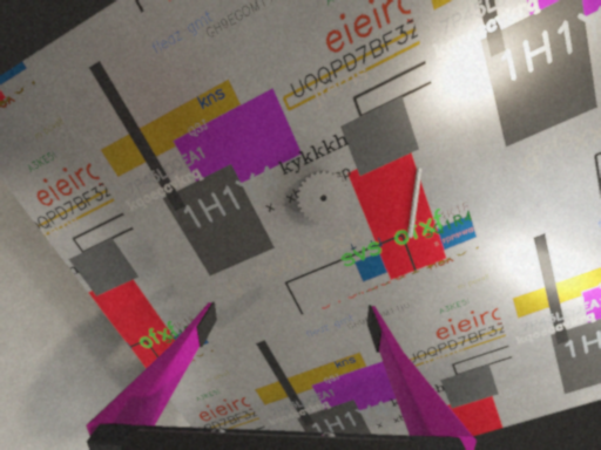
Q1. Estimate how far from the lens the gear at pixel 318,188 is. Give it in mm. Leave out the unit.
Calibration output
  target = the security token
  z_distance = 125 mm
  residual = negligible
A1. 229

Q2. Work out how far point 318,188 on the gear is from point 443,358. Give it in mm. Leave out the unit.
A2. 273

